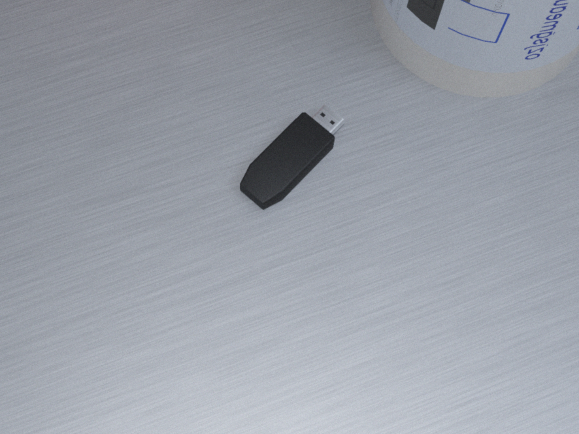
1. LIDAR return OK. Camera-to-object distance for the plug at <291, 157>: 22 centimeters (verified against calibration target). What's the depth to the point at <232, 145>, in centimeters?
22.7 centimeters
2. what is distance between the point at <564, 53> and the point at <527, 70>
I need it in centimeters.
1 centimeter
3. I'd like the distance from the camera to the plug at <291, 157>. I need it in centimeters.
22 centimeters
